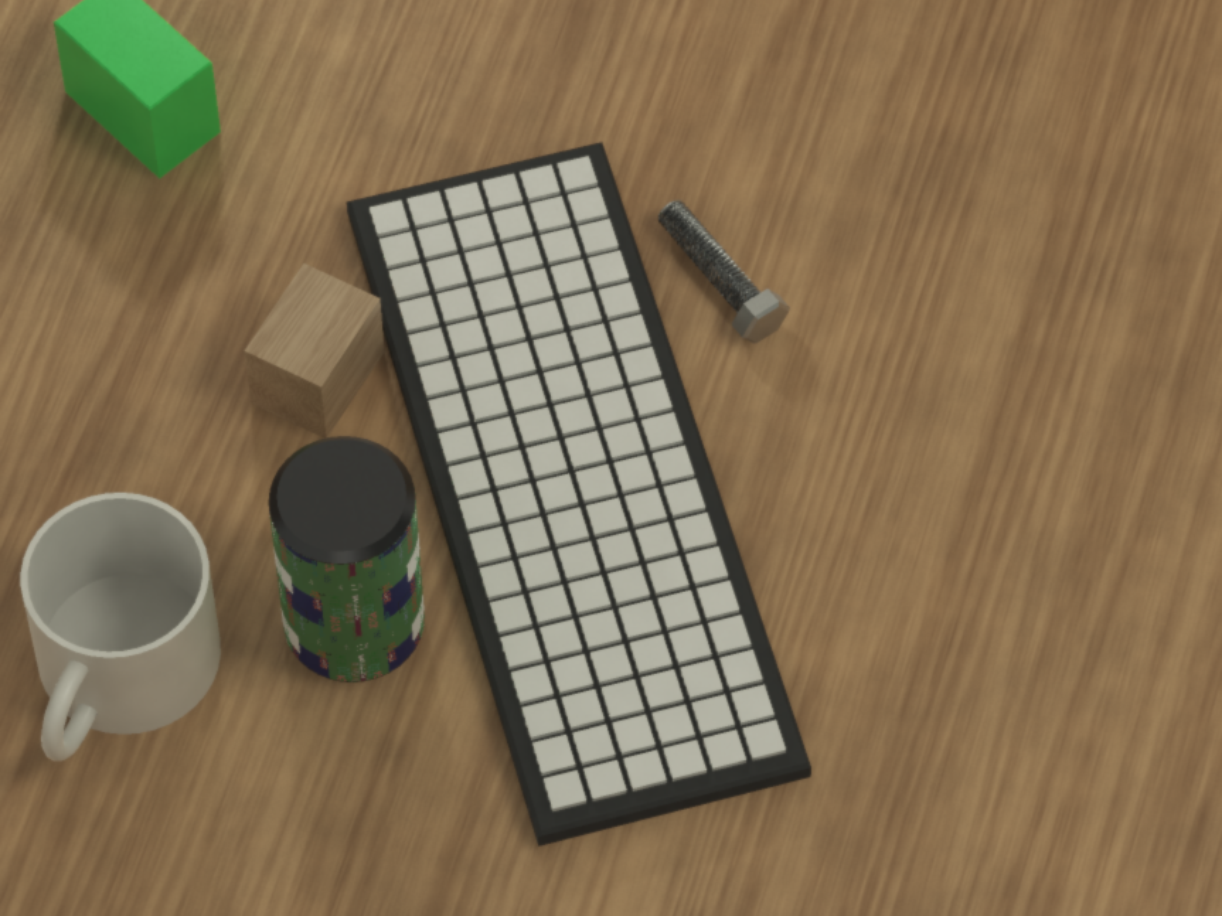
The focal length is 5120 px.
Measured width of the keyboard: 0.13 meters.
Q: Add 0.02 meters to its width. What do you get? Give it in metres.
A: 0.15
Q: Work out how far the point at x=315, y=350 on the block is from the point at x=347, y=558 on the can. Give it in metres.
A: 0.17
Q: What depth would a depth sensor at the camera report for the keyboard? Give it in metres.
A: 2.42
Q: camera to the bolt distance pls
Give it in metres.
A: 2.48
